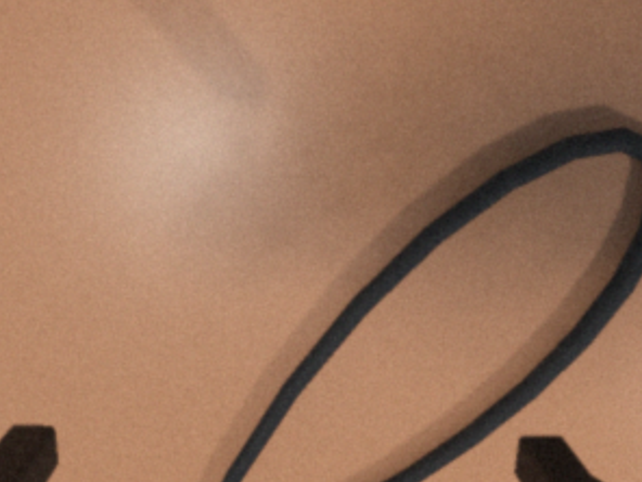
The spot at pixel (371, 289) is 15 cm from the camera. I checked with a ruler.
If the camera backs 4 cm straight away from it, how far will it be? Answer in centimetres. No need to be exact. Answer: 19 cm
